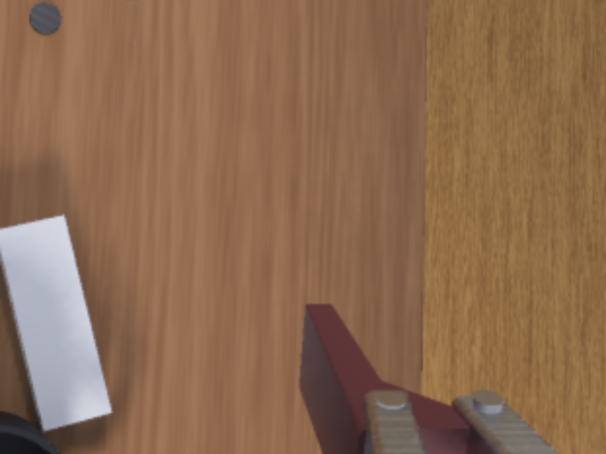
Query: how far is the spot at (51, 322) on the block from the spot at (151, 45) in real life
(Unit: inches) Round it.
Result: about 7 inches
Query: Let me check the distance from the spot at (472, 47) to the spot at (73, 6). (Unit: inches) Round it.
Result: about 47 inches
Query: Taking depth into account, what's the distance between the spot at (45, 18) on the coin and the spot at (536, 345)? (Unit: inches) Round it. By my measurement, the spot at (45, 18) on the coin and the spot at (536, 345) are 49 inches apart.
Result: 49 inches
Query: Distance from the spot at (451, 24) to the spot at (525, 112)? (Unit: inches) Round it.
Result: about 8 inches
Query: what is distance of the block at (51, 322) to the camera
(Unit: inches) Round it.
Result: about 16 inches
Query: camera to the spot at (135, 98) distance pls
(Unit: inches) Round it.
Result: about 18 inches
